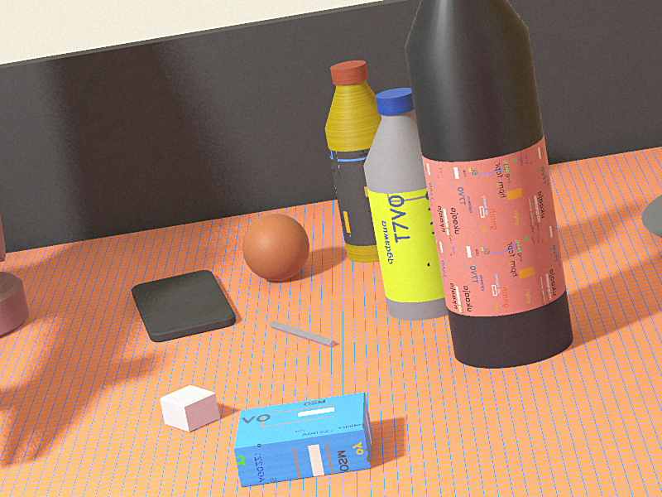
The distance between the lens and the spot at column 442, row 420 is 150 centimeters.
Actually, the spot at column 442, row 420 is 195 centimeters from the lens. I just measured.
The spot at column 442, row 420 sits 195 centimeters from the camera.
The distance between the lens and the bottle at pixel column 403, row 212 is 218 centimeters.
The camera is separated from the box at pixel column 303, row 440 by 187 centimeters.
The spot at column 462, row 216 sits 201 centimeters from the camera.
